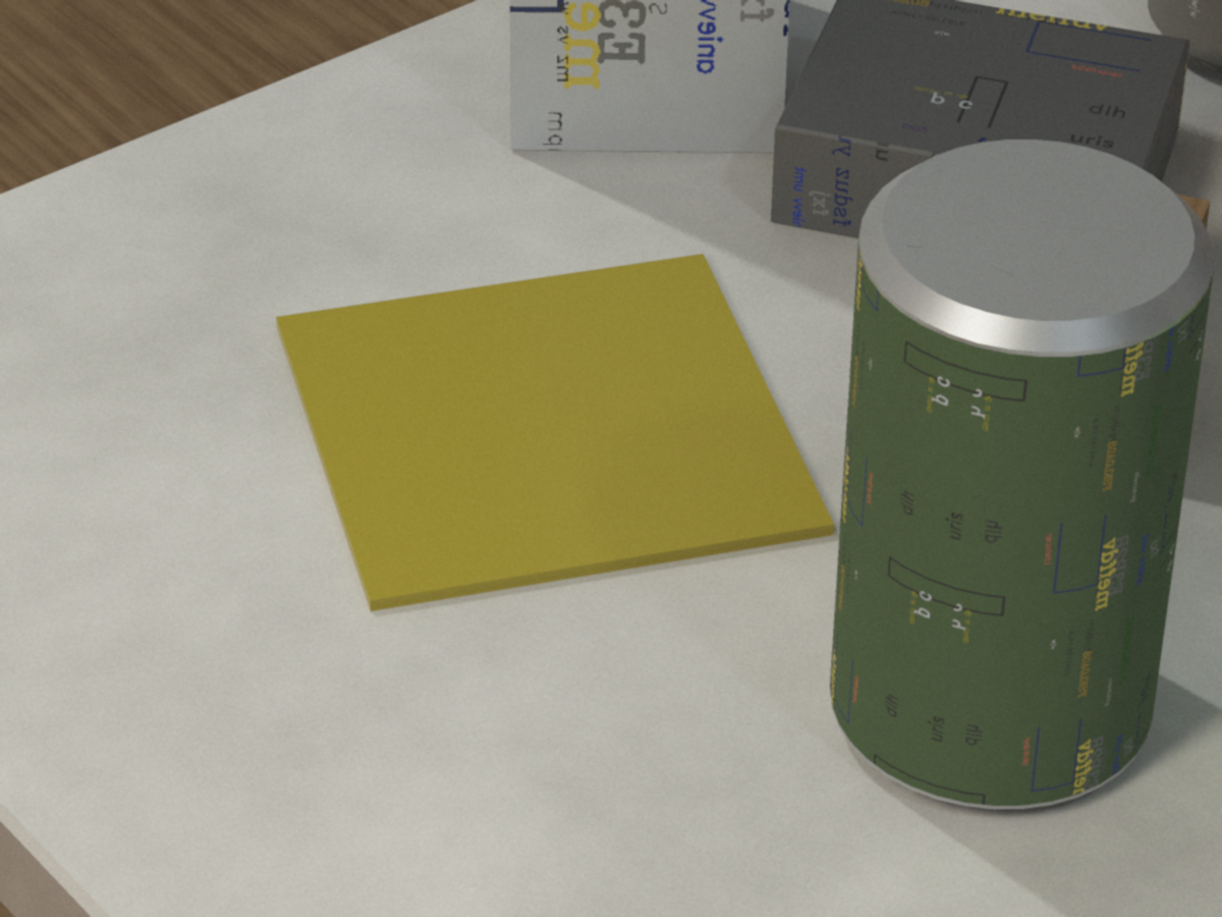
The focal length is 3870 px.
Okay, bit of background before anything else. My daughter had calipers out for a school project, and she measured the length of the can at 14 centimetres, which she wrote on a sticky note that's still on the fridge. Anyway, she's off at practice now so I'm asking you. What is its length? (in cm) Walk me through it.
Real size = 14.0 cm (your figure)
Answer: 14.0 cm
